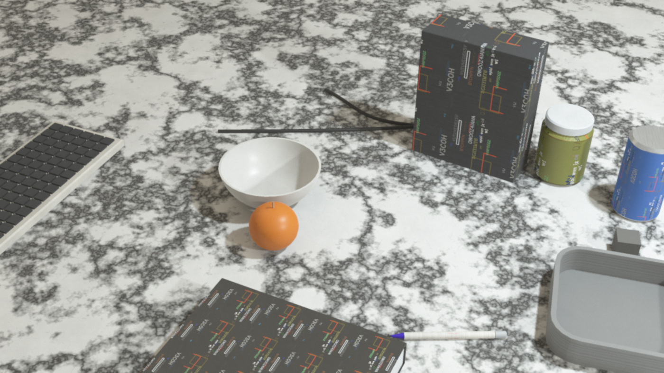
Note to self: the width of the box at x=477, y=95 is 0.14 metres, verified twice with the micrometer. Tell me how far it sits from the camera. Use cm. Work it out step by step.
Physical span = 14.0 cm (given)
Opposite edges: (417, 87), (536, 109)
Span in the image = √((536 − 417)² + (109 − 87)²) = 121 px
Focal length ≈ 860 px
Distance = focal length × physical span ÷ span in the image = 860 × 14.0 ÷ 121 = 99.5 cm
